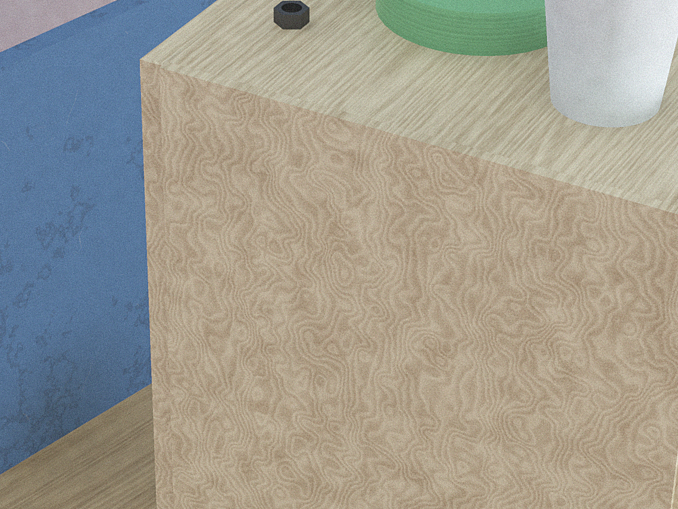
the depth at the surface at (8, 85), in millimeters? Roughly 1683 millimeters.
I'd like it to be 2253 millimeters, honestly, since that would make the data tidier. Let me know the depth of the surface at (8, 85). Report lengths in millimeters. Roughly 1683 millimeters.
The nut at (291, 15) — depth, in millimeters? Roughly 1137 millimeters.
